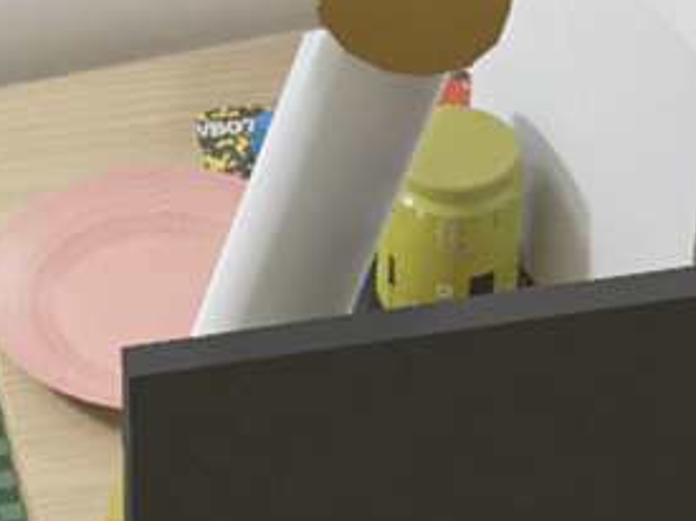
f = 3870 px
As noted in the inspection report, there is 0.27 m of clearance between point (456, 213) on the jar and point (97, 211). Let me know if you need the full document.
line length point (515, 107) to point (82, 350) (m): 0.32
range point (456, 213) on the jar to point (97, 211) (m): 0.27
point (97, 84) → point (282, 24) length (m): 0.8
